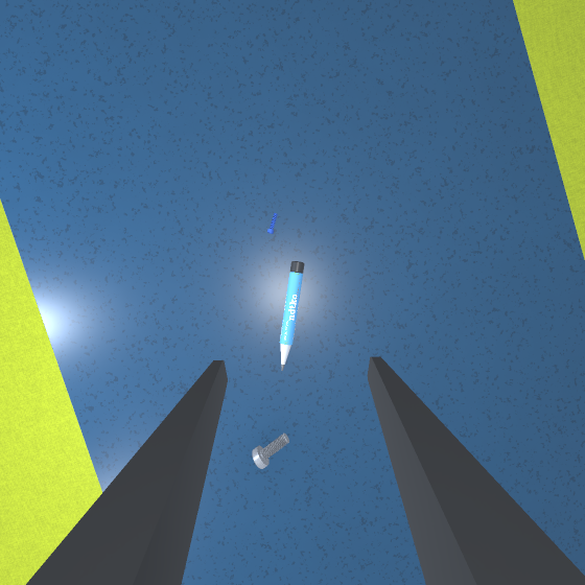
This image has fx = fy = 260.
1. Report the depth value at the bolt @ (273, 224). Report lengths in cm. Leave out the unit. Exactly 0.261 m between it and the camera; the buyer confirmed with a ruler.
26.1
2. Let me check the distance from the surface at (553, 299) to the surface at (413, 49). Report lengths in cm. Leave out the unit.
29.5
